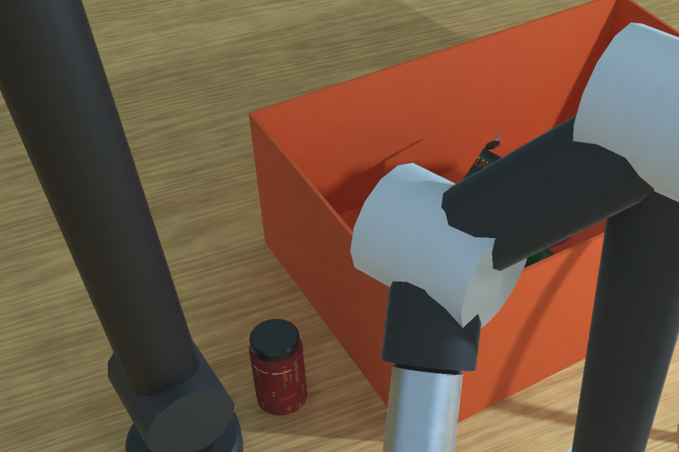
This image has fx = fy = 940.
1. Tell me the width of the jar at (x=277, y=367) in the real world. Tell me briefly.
Measured across, the jar at (x=277, y=367) comes to 2.3 inches.
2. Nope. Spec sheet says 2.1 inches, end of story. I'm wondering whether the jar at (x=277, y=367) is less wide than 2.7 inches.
Yes
